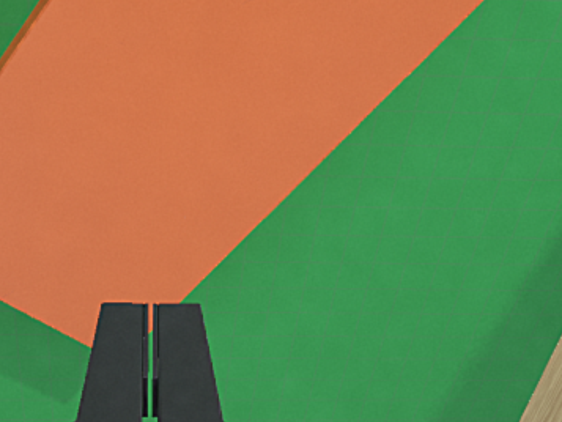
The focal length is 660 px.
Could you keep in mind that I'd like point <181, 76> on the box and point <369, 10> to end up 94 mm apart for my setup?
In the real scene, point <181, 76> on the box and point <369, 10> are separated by 59 mm, point to point.
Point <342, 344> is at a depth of 338 mm.
